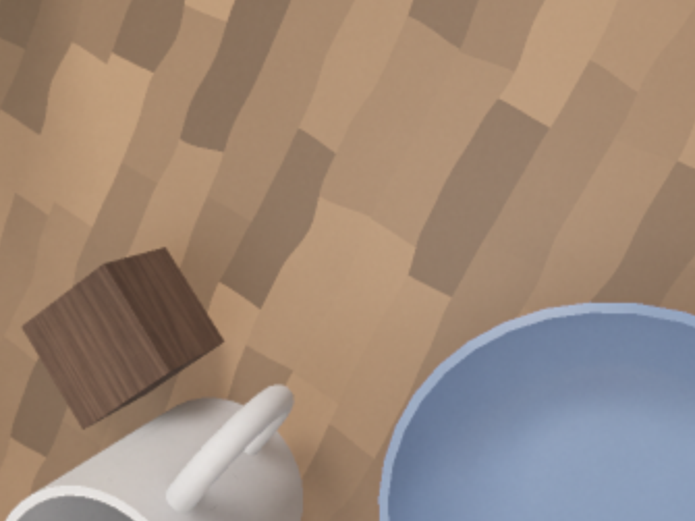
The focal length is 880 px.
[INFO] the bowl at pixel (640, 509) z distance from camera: 30 cm
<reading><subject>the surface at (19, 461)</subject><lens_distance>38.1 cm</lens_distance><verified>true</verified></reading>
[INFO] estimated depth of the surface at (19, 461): 38.1 cm
